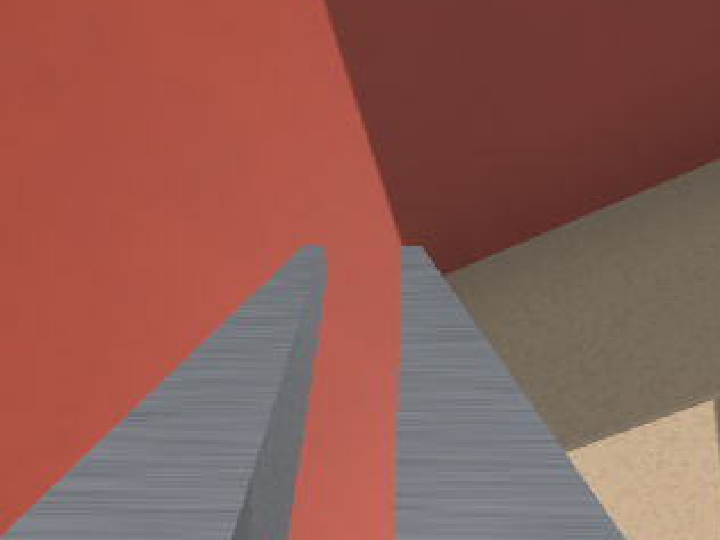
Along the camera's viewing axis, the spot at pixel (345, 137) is 19 cm out.
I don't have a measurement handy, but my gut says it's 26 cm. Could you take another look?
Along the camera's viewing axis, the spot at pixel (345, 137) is 19 cm out.
